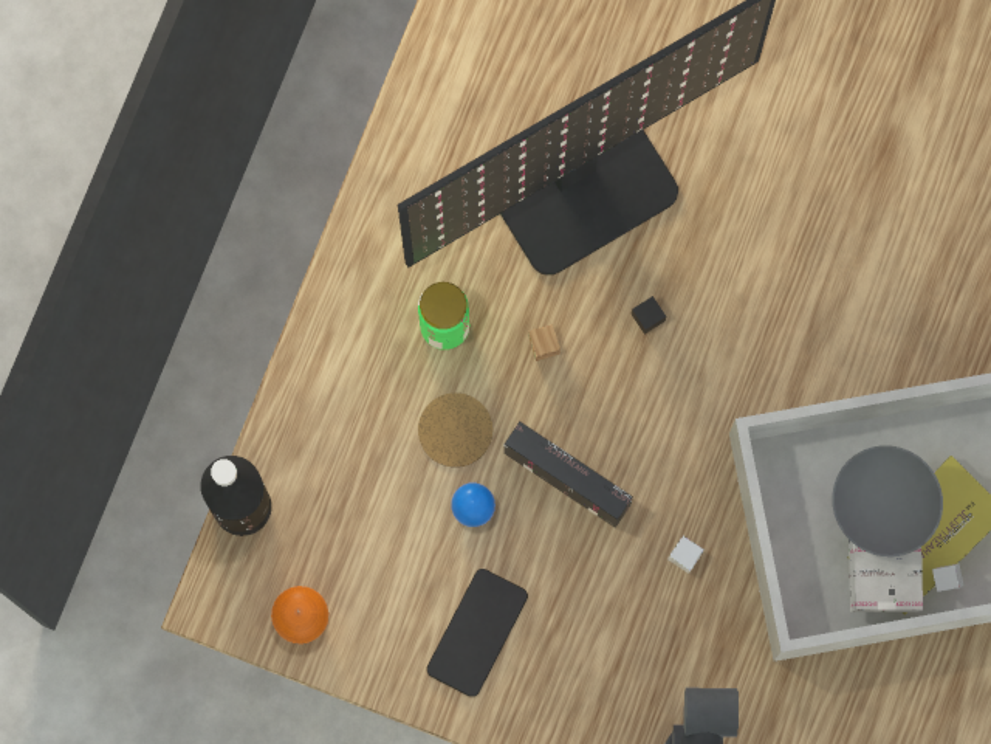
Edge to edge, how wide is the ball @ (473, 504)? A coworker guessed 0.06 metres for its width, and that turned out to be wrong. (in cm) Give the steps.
Distance ~ 428.3 cm
Edge pixels: (457, 520), (487, 490)
Size in the image = sqrt((487 - 457)**2 + (520 - 490)**2) = 42 px
Focal length ~ 3350 px
Physical size = distance * size in the image / focal length = 428.3 * 42 / 3350 = 5.4 cm
